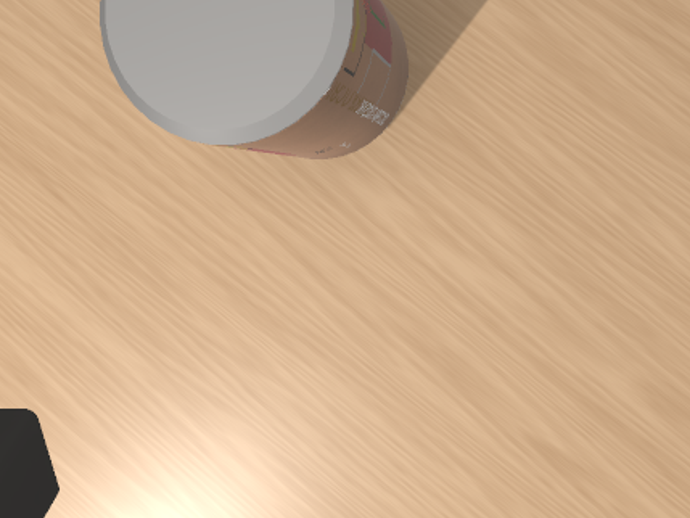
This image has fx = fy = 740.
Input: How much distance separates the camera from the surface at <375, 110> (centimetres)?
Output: 26 centimetres
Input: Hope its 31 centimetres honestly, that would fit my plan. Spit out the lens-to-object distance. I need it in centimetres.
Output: 26 centimetres
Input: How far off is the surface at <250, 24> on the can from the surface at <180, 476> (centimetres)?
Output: 22 centimetres
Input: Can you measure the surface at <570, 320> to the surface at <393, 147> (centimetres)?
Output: 10 centimetres
